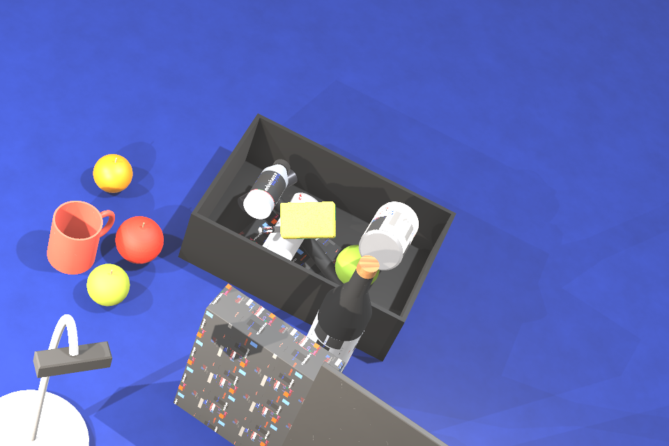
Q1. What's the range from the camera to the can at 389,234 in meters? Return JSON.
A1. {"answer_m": 2.17}

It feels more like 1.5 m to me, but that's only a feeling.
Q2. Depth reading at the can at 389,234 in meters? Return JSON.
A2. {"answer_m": 2.17}

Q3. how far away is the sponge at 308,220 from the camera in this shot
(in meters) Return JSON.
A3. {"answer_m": 2.21}

